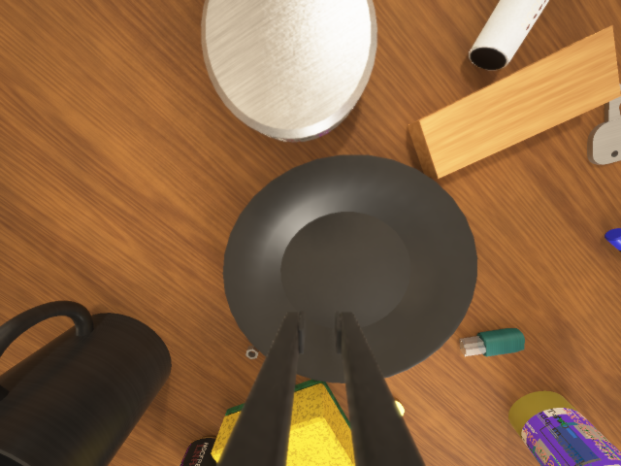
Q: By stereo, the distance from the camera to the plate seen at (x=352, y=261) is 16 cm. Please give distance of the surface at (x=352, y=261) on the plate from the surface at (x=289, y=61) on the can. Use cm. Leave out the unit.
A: 11
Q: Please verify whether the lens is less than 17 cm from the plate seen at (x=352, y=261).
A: yes
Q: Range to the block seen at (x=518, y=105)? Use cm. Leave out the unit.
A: 12
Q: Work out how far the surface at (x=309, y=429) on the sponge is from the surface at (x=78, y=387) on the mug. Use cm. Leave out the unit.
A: 14
